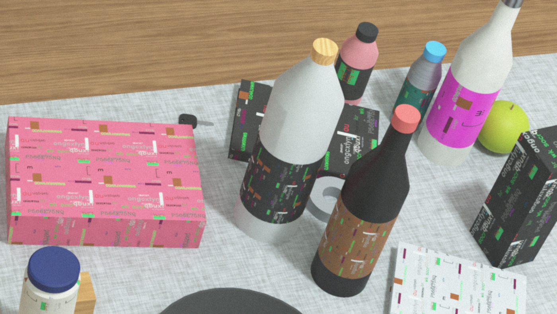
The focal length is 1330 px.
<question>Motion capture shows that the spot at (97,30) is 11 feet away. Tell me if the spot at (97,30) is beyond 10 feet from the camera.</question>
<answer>Yes</answer>
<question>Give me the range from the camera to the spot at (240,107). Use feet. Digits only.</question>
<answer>7</answer>
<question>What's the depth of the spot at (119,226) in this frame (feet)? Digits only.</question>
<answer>6</answer>
